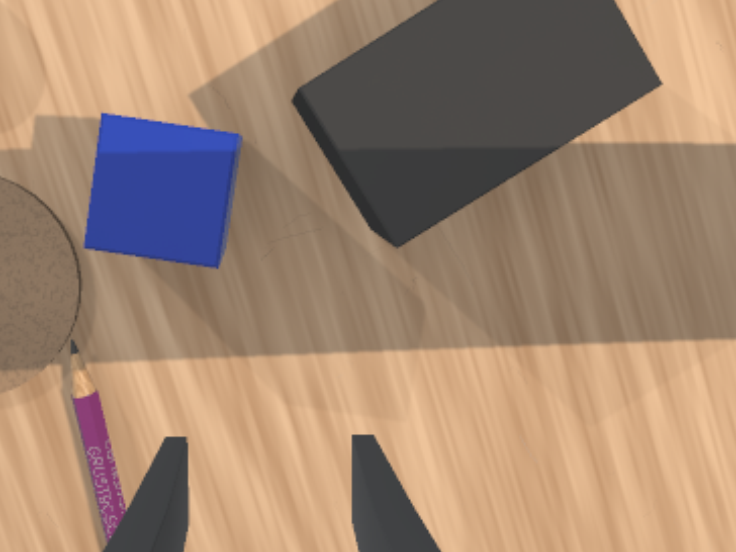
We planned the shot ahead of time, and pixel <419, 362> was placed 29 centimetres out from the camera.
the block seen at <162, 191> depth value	21 centimetres
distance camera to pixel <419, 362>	29 centimetres
